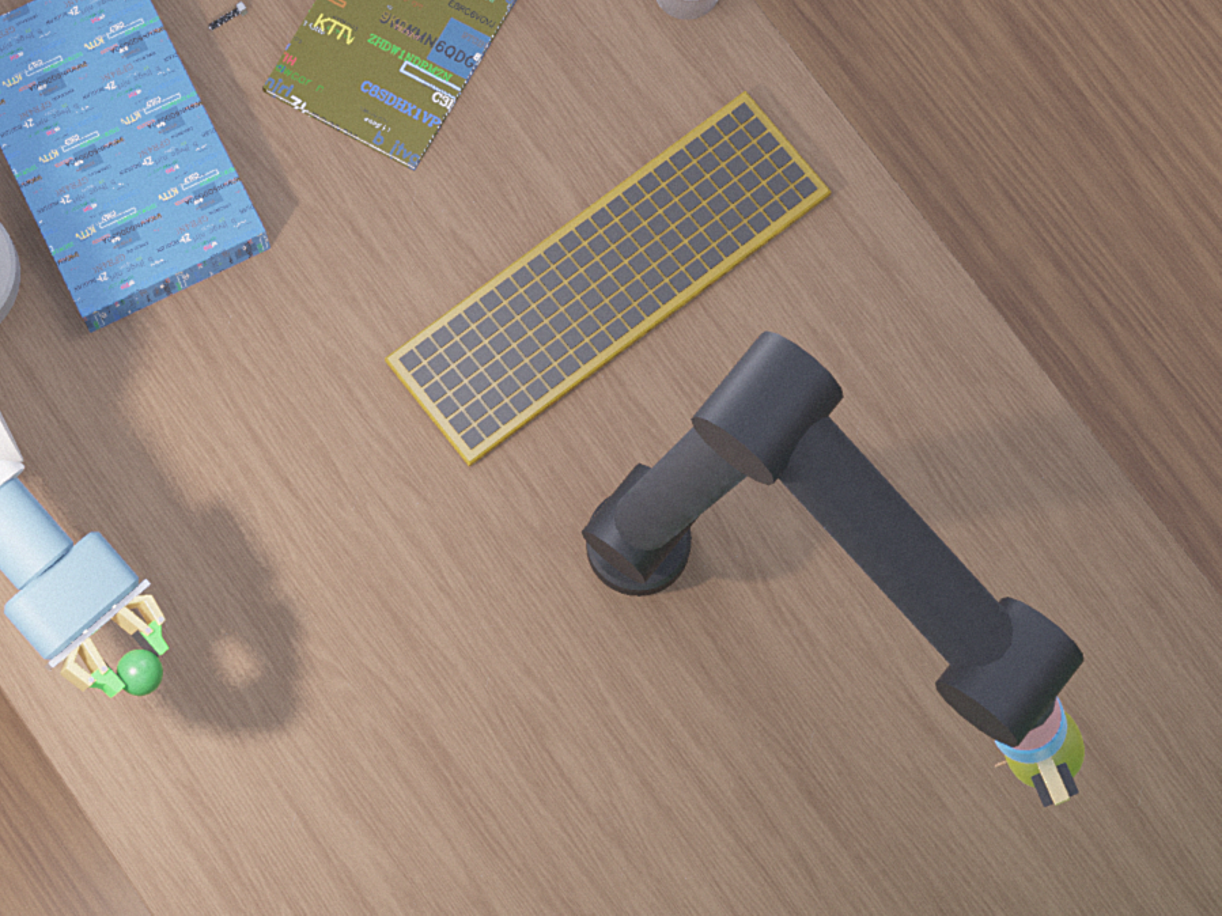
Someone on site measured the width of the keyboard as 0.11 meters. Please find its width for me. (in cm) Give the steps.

True size ≈ 11.0 cm (as stated)
So the width is 11.0 cm.
